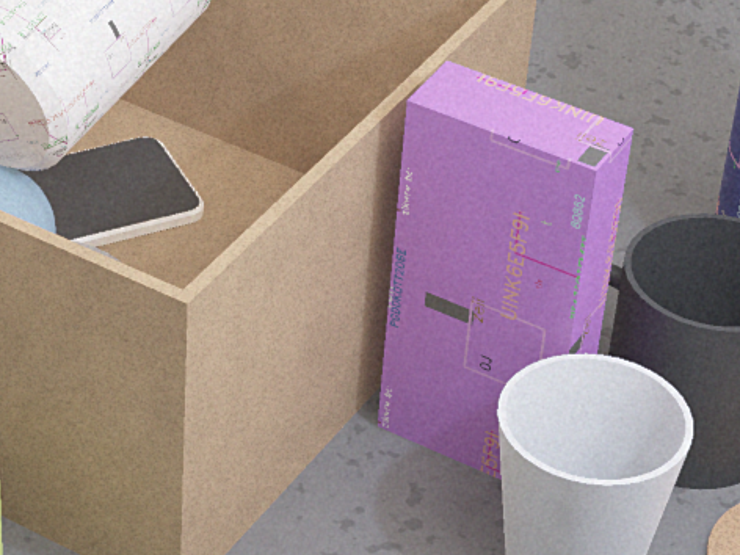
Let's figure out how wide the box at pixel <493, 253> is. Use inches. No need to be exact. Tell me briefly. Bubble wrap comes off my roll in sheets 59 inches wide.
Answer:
The physical width of the box at pixel <493, 253> comes out to 4 inches.
